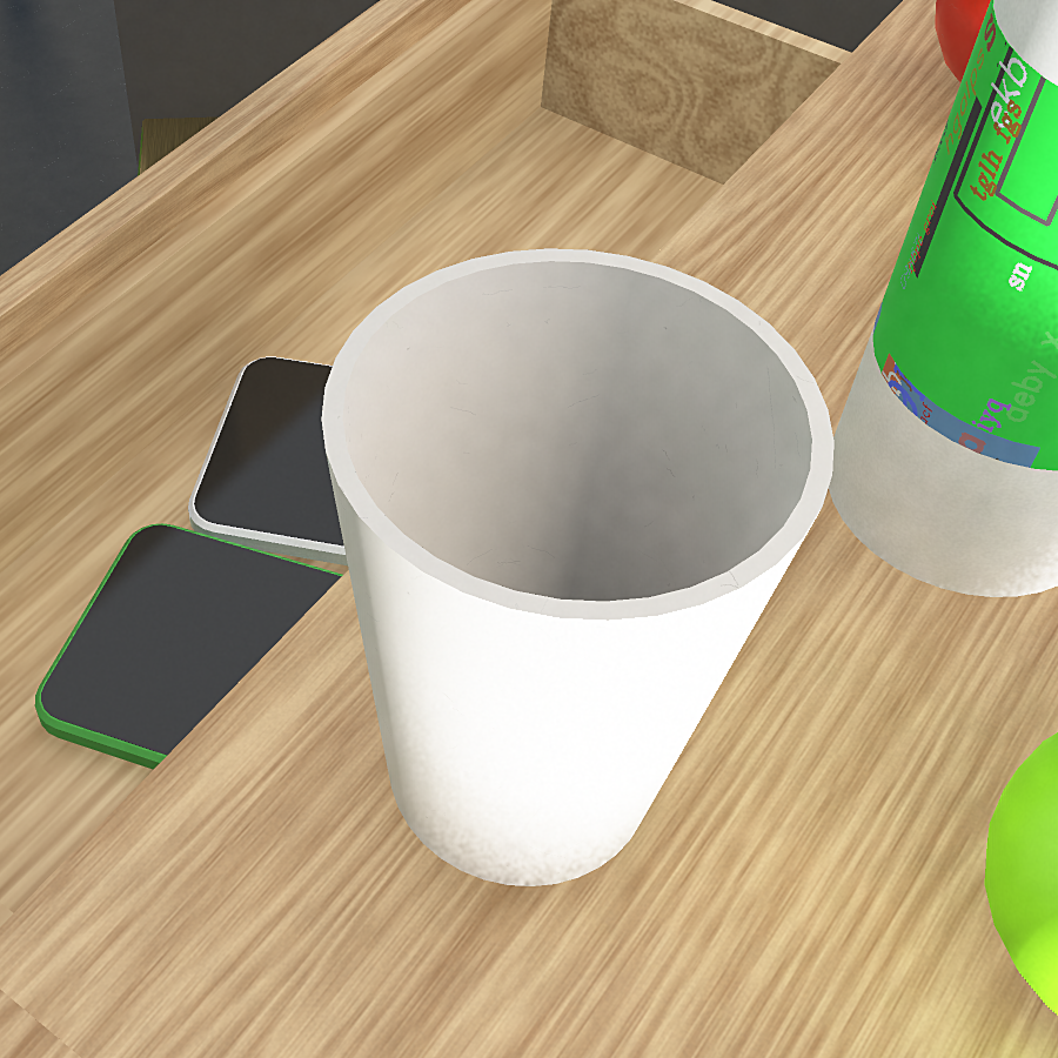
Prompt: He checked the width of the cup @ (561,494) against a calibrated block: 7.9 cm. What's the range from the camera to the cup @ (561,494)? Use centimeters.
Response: 30.9 centimeters.

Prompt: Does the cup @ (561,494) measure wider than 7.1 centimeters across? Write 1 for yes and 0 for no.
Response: 1

